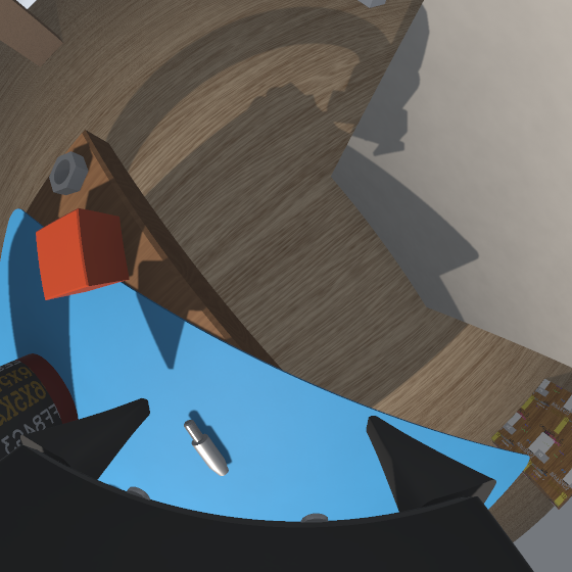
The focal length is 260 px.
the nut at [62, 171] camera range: 9cm
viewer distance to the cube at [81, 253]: 7cm
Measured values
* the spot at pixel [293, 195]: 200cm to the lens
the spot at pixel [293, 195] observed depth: 200cm
